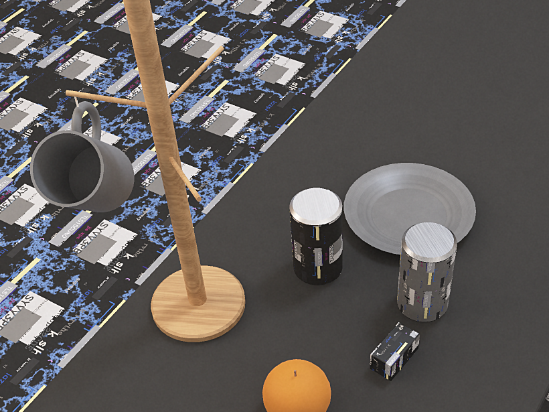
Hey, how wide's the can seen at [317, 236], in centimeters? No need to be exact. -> 6cm.
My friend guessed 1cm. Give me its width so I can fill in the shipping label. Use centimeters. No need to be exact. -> 6cm.
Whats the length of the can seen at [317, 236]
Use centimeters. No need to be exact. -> 13cm.
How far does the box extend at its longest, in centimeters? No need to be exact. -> 7cm.
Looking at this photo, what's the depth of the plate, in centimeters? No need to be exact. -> 122cm.
